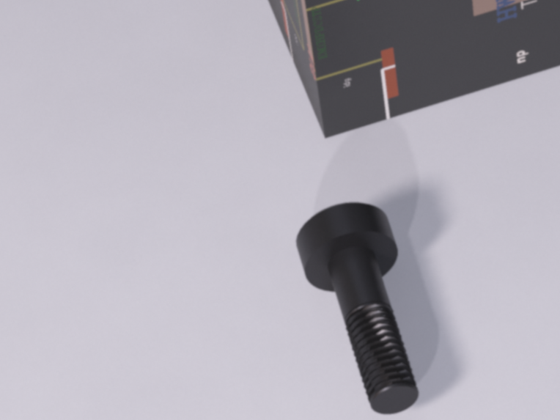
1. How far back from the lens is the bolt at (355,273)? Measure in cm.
76.6 cm
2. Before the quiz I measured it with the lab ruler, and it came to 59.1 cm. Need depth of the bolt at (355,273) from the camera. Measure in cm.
59.1 cm
